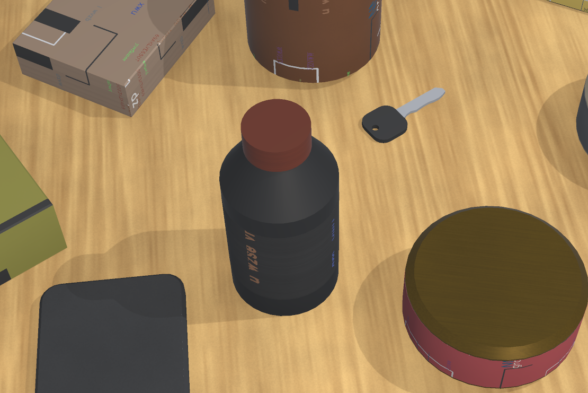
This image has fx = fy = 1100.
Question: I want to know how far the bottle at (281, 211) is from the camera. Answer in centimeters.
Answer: about 47.7 cm

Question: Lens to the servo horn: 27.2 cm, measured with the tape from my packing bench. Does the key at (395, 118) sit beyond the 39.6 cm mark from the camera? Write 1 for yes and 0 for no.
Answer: 1

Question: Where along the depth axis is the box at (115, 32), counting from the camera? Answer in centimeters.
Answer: about 62.5 cm

